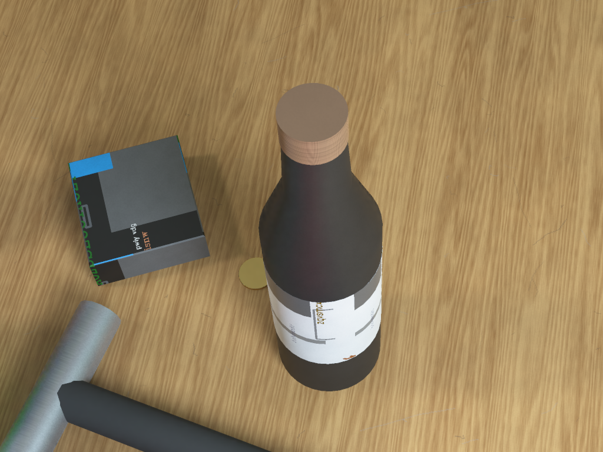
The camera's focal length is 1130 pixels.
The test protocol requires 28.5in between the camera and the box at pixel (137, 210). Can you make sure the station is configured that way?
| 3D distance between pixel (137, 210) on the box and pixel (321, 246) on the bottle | 8in |
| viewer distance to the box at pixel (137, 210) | 27in |
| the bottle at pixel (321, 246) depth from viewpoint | 20.3in |
